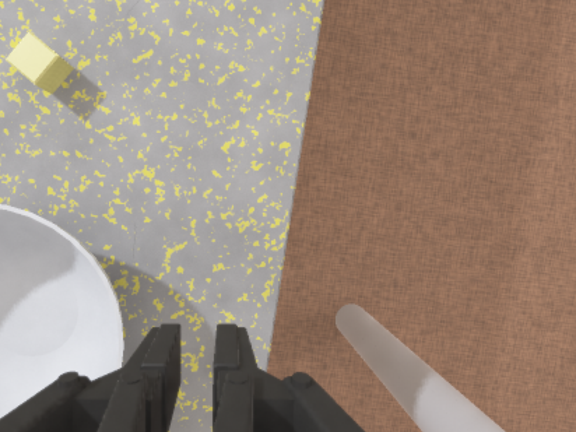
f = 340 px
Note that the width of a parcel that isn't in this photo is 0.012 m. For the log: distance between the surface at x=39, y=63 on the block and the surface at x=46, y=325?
Close to 0.21 m.

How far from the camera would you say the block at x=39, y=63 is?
0.21 m.

